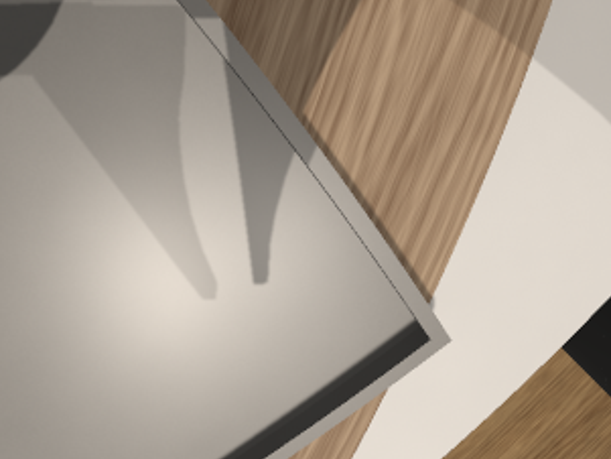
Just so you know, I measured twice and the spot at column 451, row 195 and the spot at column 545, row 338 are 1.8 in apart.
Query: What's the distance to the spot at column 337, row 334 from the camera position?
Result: The depth is 6 in.
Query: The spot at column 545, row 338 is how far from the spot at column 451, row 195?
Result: That's given as 1.8 in.
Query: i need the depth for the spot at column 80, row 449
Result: 5.8 in from the camera.
